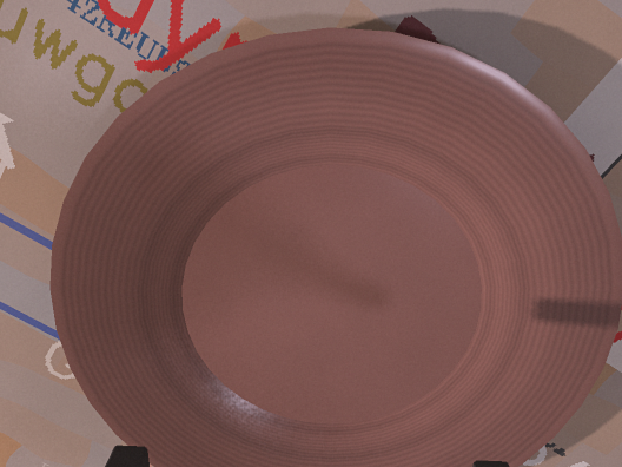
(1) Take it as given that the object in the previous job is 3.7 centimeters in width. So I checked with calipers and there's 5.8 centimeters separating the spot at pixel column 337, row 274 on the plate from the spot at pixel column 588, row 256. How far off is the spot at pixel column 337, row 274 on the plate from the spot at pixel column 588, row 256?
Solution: 5.8 centimeters.
